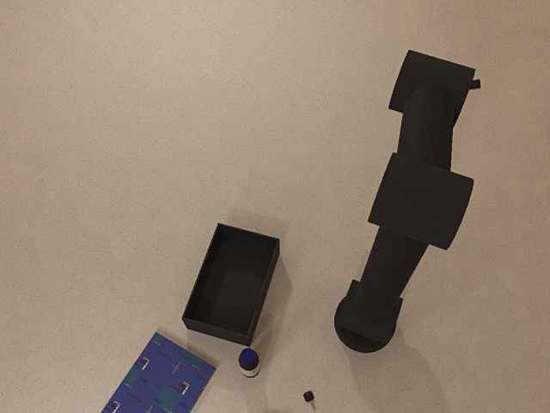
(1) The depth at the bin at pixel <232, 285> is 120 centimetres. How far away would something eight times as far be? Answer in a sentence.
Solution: Going by the figure you gave, it's 960 centimetres.
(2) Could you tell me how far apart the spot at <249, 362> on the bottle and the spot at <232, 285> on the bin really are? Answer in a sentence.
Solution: A string stretched from the spot at <249, 362> on the bottle to the spot at <232, 285> on the bin would measure 22 centimetres.
